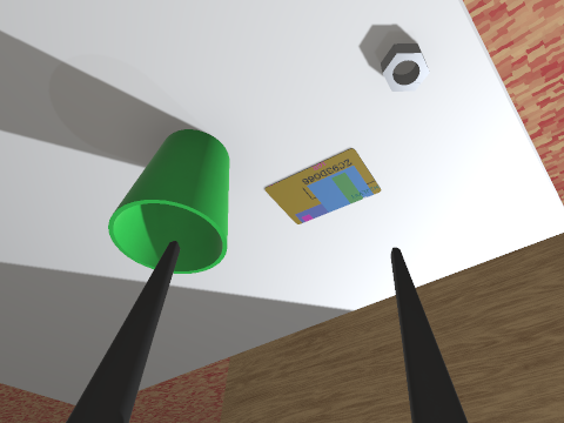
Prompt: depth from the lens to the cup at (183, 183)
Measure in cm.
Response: About 26.2 centimeters

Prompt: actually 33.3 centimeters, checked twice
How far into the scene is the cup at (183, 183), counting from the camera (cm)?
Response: 33.3 centimeters

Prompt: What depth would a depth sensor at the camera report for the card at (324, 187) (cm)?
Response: About 44.1 centimeters

